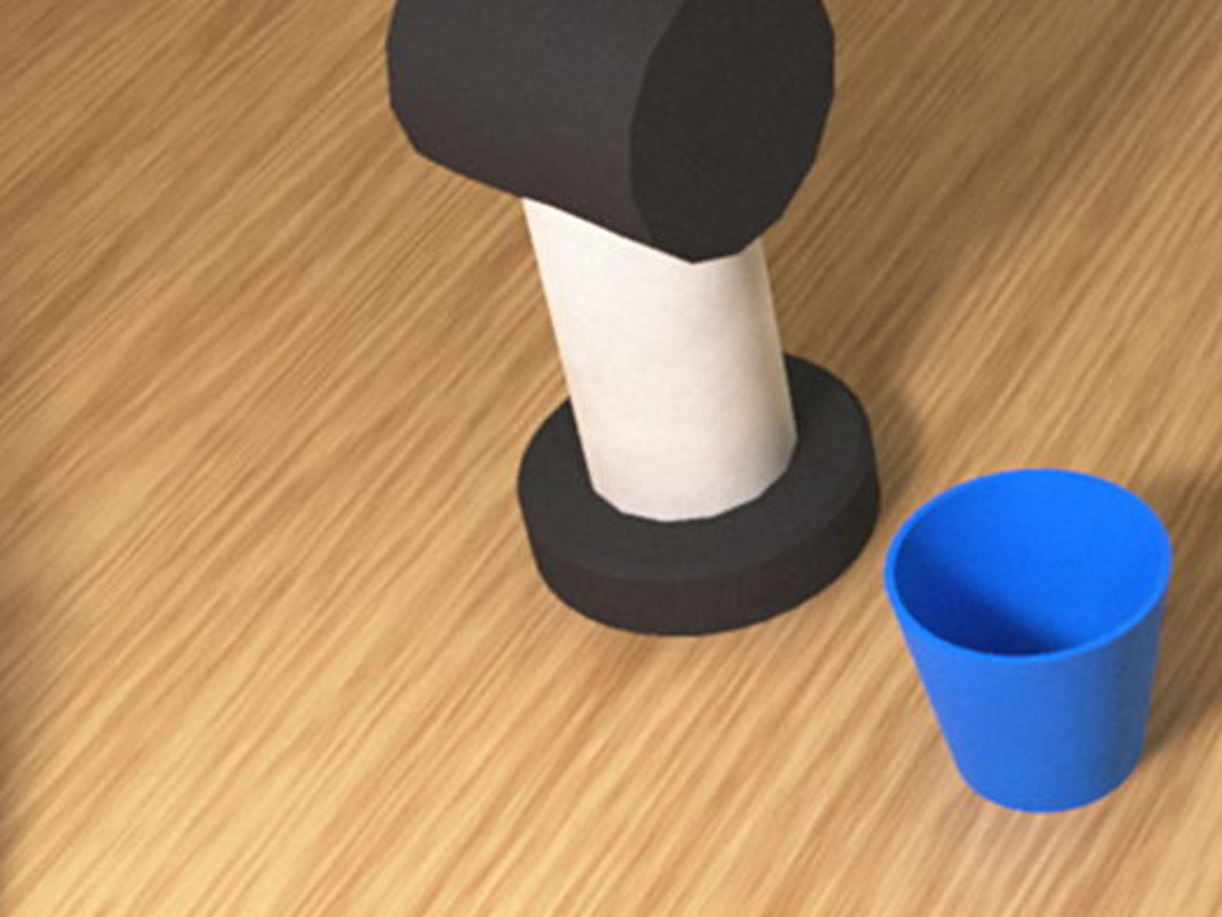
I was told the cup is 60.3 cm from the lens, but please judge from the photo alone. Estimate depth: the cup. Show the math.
Physical size ≈ 8.1 cm
Edges: (925, 684), (1167, 586)
Size in the image = sqrt((1167 - 925)^2 + (684 - 586)^2) = 261 px
Focal length ≈ 2810 px
Depth = focal length * physical size / size in the image = 2810 * 8.1 / 261 = 87.2 cm
